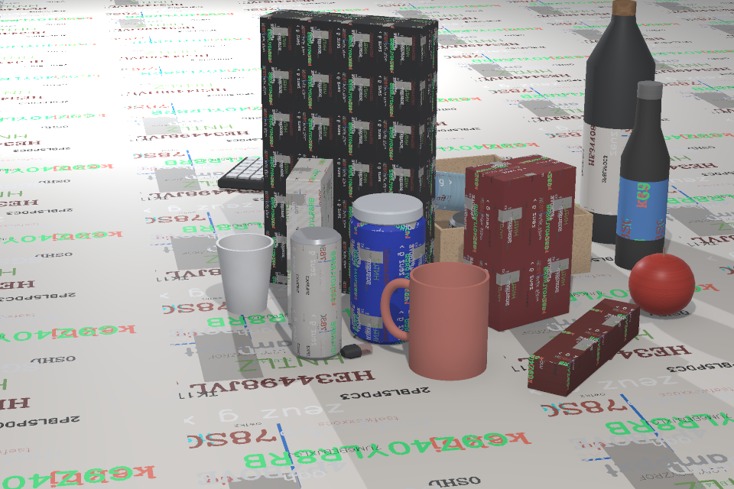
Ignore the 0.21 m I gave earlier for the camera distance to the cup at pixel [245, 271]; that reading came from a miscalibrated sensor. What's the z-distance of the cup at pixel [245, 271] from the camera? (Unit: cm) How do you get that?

Real size ≈ 9.7 cm
Endpoints: (244, 233), (244, 314)
Size in the image = 314 - 233 = 81 px
Focal length ≈ 1440 px
Depth = focal length · real size / size in the image = 1440 · 9.7 / 81 = 172.4 cm
